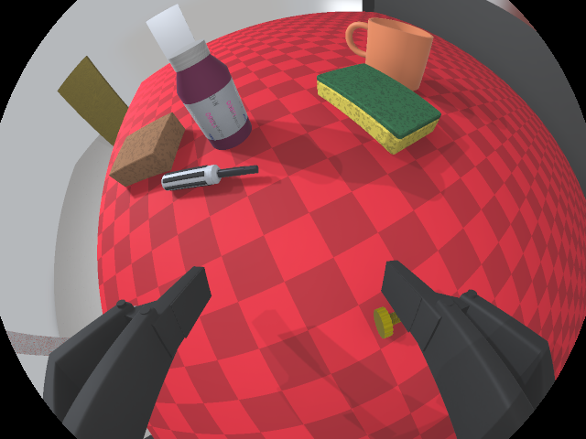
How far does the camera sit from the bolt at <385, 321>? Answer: 0.085 metres.
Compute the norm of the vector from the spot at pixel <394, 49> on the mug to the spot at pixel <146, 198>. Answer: 0.315 metres.
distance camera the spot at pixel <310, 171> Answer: 0.146 metres.
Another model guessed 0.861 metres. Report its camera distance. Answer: 0.146 metres.
